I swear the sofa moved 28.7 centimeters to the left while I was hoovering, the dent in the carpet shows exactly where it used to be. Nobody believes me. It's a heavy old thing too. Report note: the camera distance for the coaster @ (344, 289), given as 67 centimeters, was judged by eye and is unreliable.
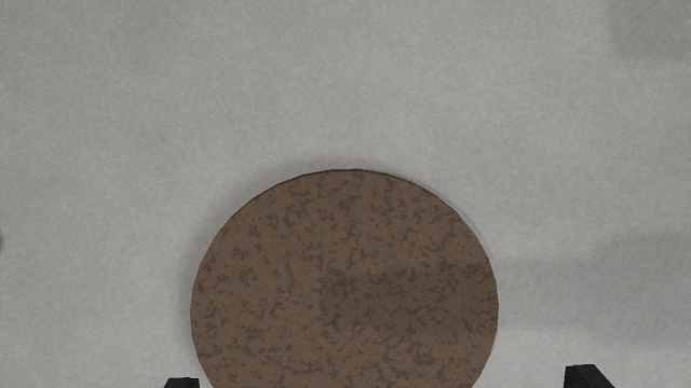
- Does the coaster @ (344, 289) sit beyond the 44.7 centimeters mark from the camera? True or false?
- false
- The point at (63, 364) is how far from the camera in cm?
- 18.5 centimeters
